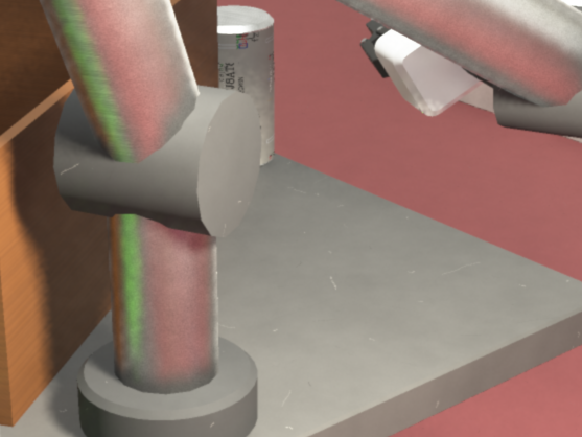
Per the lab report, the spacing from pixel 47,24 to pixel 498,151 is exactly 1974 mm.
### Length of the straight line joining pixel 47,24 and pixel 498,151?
It comes to 1974 mm.

